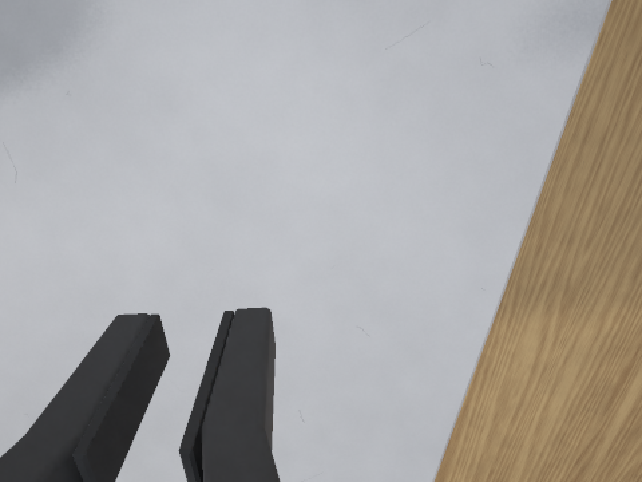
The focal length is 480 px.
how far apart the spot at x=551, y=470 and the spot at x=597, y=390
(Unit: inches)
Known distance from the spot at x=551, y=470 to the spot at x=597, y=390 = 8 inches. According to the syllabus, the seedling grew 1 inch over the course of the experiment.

8 inches.

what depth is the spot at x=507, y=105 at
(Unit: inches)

5 inches.

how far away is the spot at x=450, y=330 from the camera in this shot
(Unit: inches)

7 inches.

